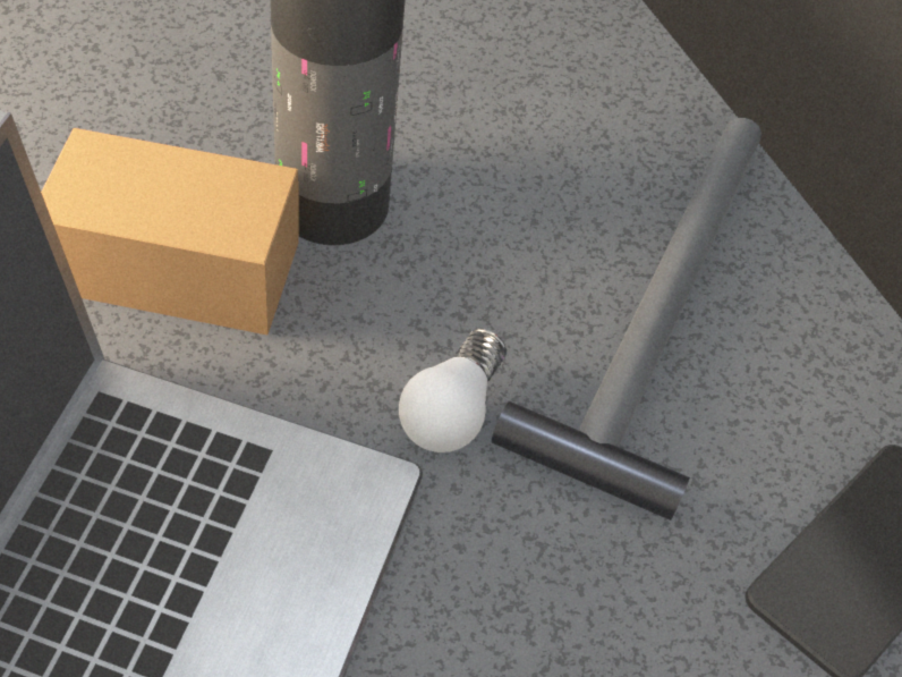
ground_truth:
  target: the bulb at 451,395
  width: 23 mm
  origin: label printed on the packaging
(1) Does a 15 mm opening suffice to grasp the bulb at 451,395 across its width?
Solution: No.
